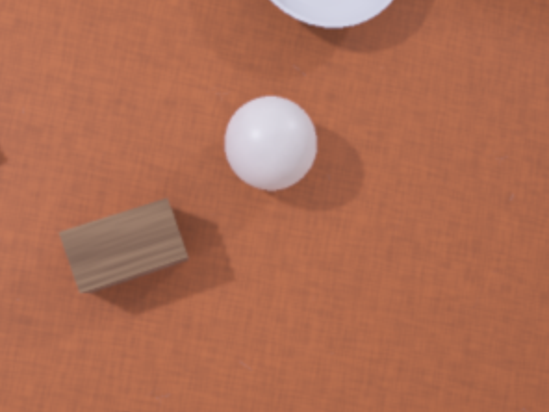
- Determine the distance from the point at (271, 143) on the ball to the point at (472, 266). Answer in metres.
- 0.201 meters.
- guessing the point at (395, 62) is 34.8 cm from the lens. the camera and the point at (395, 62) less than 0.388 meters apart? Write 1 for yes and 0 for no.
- 0
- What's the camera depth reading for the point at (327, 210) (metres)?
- 0.479 meters.
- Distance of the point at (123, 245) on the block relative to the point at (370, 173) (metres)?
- 0.201 meters.
